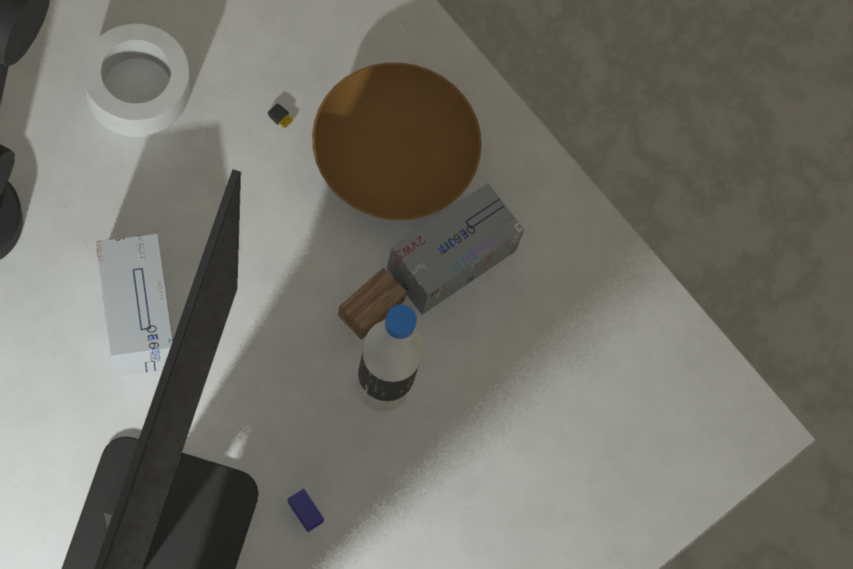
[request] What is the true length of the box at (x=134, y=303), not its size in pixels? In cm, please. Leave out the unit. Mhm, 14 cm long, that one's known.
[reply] 14
